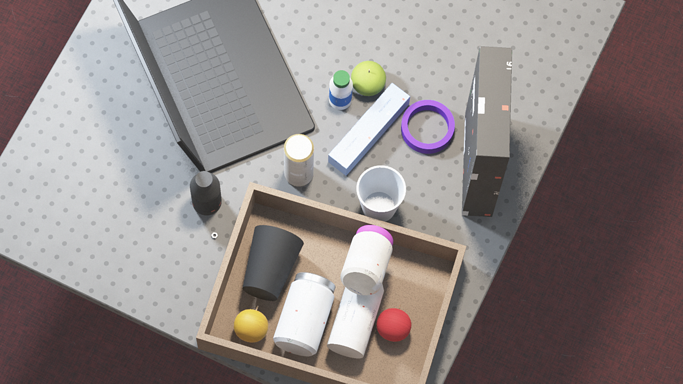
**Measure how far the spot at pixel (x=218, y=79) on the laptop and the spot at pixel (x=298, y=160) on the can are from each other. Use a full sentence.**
Between the spot at pixel (x=218, y=79) on the laptop and the spot at pixel (x=298, y=160) on the can, the distance is 28 cm.

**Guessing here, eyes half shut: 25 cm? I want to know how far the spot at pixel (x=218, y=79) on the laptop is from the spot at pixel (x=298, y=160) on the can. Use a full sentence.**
The spot at pixel (x=218, y=79) on the laptop and the spot at pixel (x=298, y=160) on the can are 28 cm apart.

